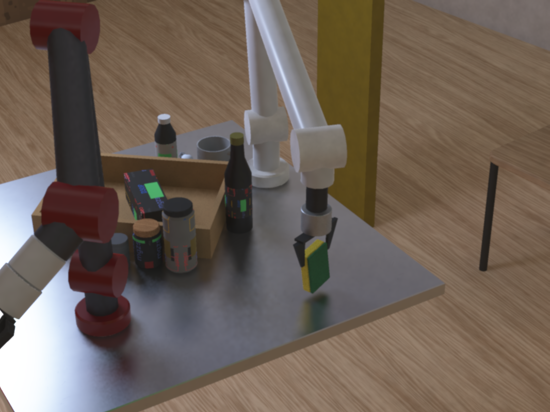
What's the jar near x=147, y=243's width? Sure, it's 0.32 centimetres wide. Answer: It looks closer to 6 centimetres, so I'd double-check that 0.32 centimetres.
